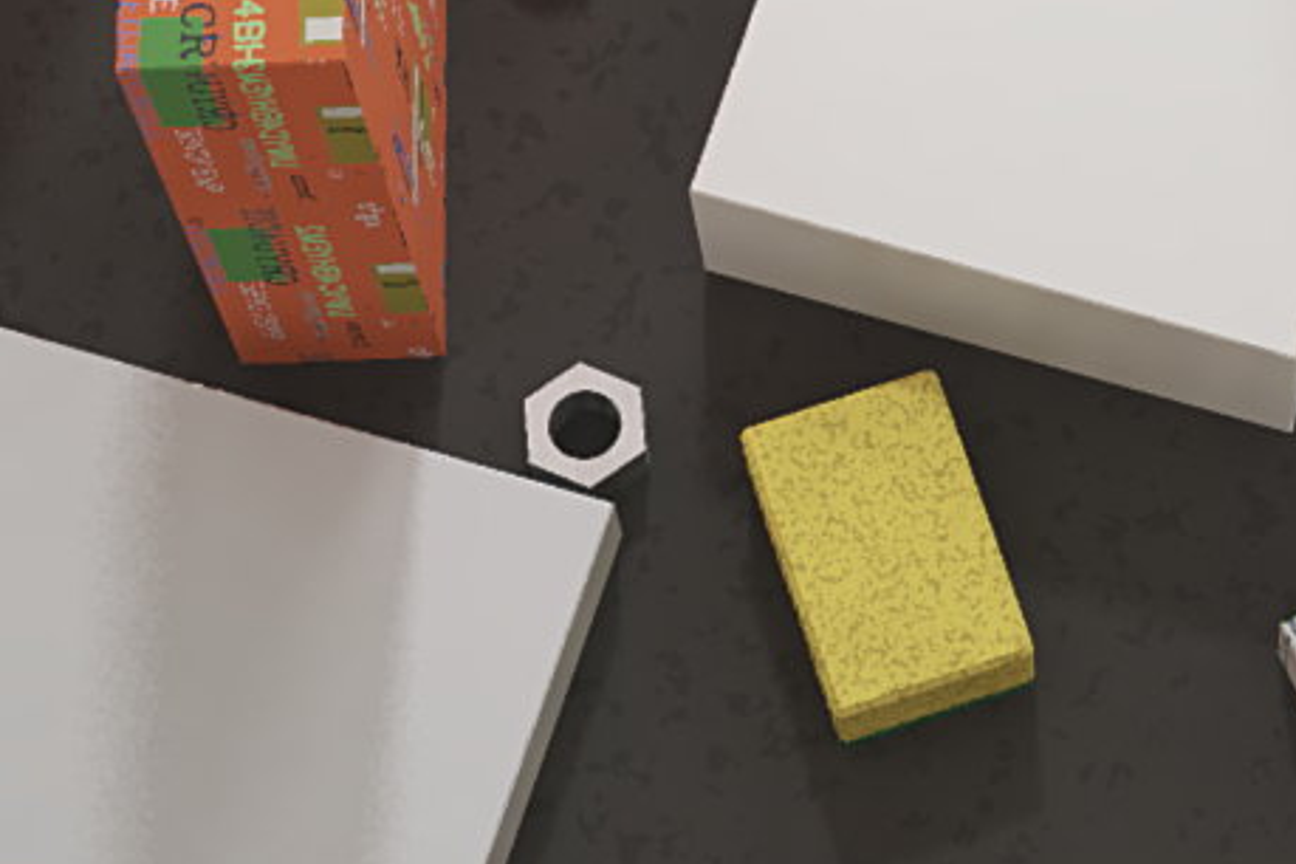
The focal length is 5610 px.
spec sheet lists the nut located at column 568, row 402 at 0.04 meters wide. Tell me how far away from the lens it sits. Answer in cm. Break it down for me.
Physical span ≈ 4.0 cm (from the question)
Edge pixels: (528, 438), (646, 429)
Span in pixels = sqrt((646 - 528)^2 + (438 - 429)^2) = 118 px
Distance = focal length * physical span / span in pixels = 5610 * 4.0 / 118 = 190.2 cm
